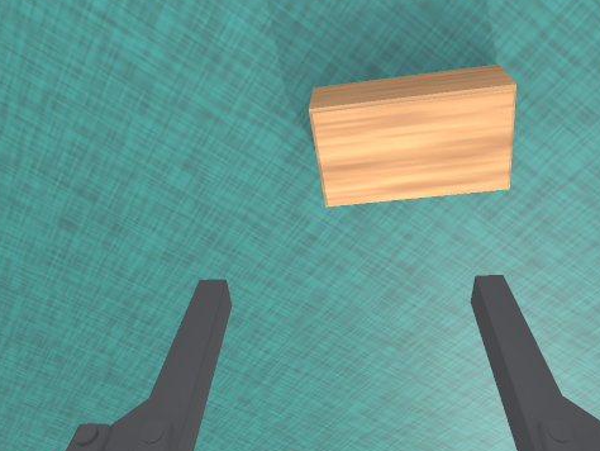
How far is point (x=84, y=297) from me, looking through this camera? ~292mm
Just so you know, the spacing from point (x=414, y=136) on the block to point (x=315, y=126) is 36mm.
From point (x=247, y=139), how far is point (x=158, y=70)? ~44mm
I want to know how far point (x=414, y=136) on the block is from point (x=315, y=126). 36mm
